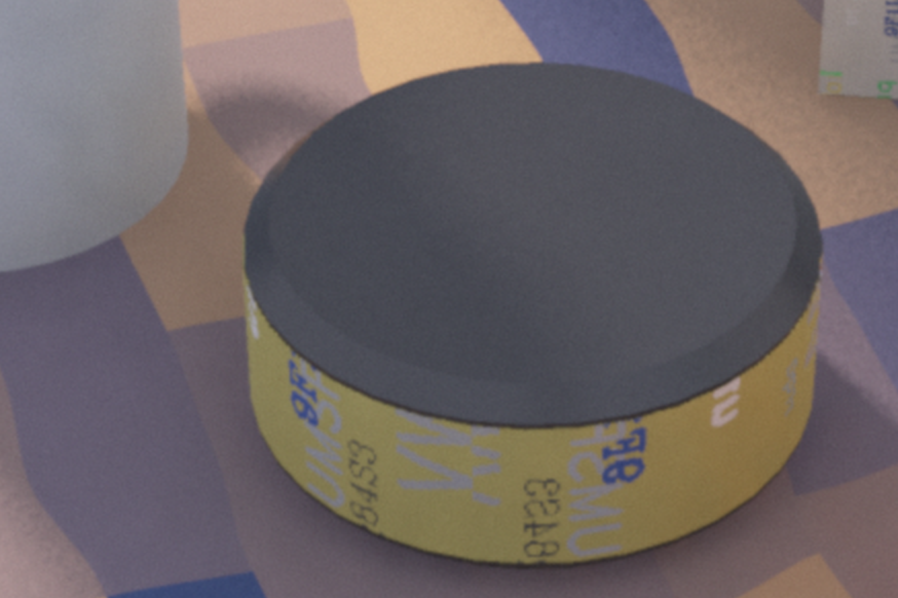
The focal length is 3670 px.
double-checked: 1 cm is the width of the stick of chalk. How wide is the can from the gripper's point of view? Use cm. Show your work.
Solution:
Distance from the camera ≈ 52.8 cm
Edges: (247, 315), (816, 315)
Apparent size = 816 − 247 = 569 px
Real size = distance from the camera × apparent size / focal length = 52.8 × 569 / 3670 = 8.2 cm
